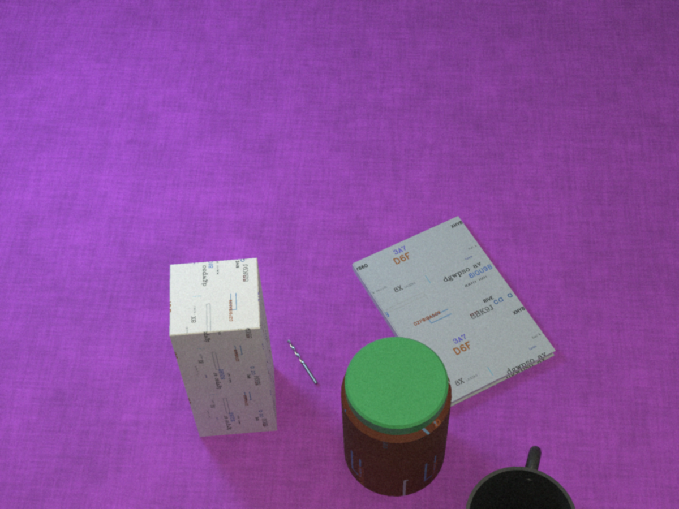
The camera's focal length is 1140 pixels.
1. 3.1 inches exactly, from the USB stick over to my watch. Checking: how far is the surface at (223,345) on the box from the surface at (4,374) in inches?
~11.3 inches.
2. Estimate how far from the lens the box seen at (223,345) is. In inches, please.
~35.5 inches.
